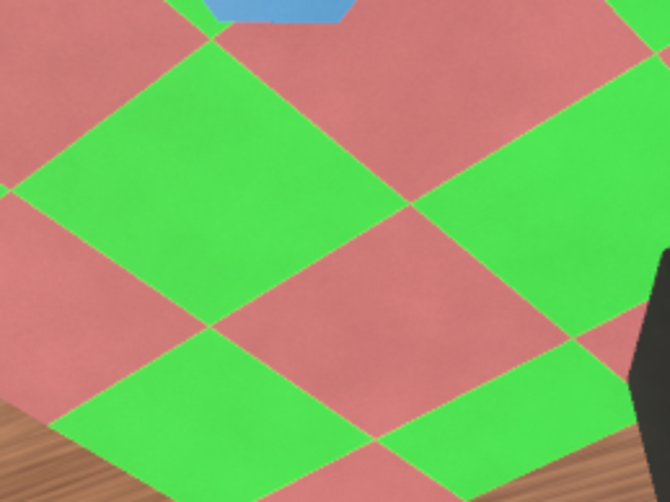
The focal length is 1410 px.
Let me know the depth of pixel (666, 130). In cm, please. 25.7 centimeters
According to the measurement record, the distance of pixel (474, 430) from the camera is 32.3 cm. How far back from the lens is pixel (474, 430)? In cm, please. 32.3 centimeters
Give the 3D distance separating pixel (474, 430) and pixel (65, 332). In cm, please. 9.5 centimeters
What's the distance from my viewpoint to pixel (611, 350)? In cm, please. 30.3 centimeters
